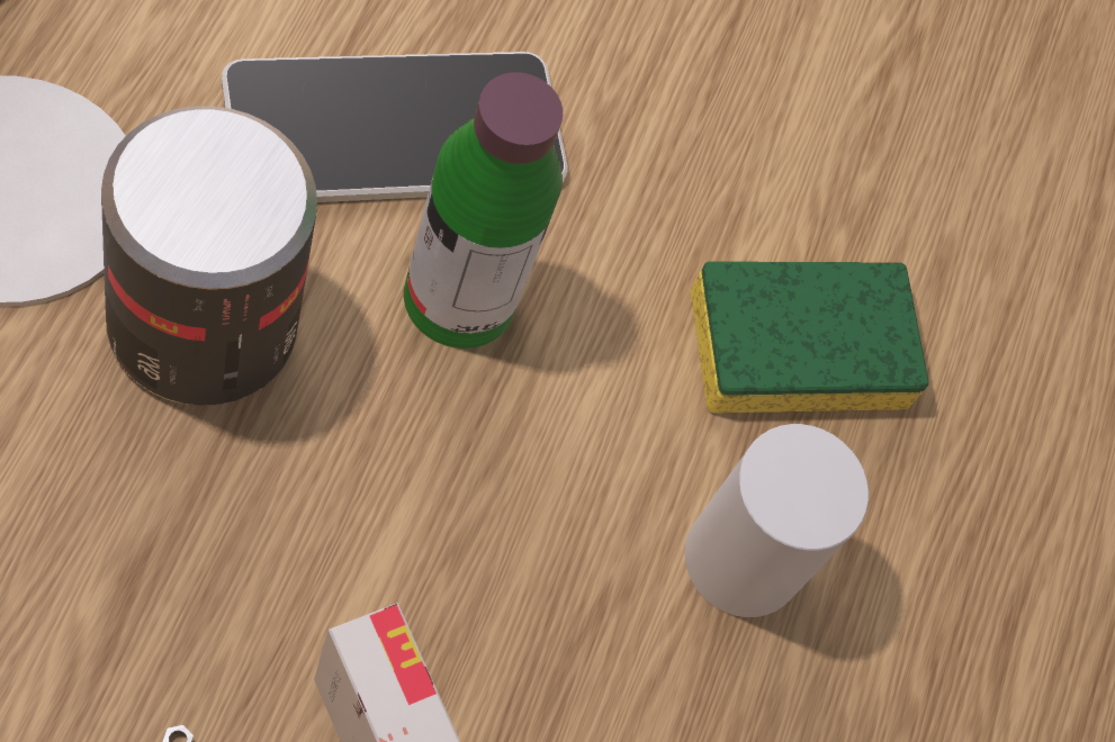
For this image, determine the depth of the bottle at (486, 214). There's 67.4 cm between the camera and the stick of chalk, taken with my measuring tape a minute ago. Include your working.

True span ≈ 4.5 cm
Endpoints: (429, 188), (544, 231)
Apparent span = √((544 - 429)² + (231 - 188)²) = 123 px
Focal length ≈ 1910 px
Distance = focal length × true span / apparent span = 1910 × 4.5 / 123 = 69.9 cm
